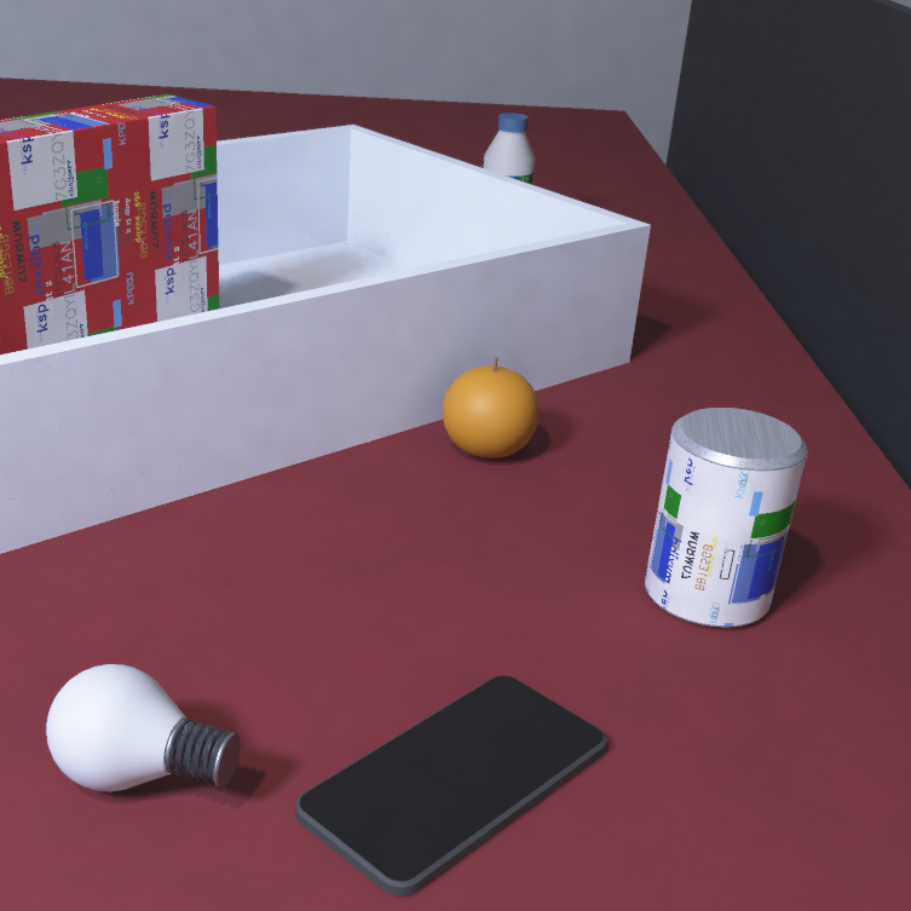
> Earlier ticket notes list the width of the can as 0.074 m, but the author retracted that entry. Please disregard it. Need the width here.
0.071 m
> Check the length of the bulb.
0.076 m
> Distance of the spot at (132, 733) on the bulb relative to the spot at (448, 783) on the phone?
0.147 m
